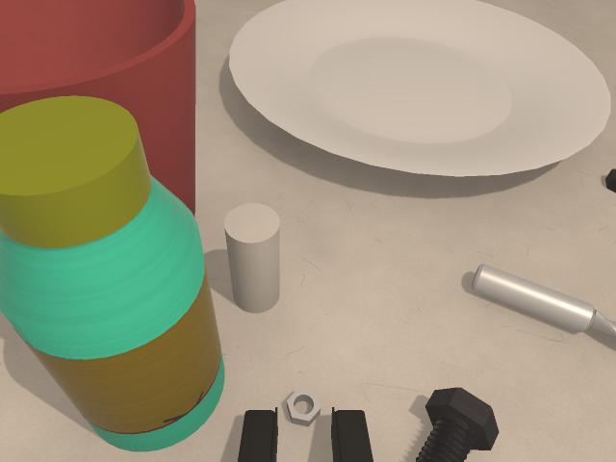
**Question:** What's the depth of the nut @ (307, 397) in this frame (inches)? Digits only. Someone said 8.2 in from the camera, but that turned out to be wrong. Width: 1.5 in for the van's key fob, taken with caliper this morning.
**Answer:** 6

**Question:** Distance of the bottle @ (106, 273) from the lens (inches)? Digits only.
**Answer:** 3.6

